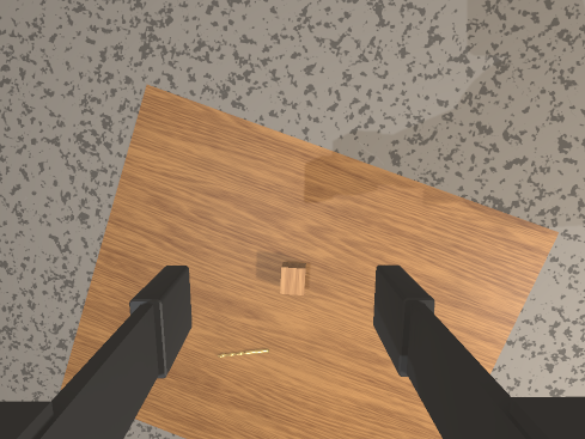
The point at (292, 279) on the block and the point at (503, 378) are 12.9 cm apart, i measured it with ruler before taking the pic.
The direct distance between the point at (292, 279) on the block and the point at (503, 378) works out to 12.9 cm.
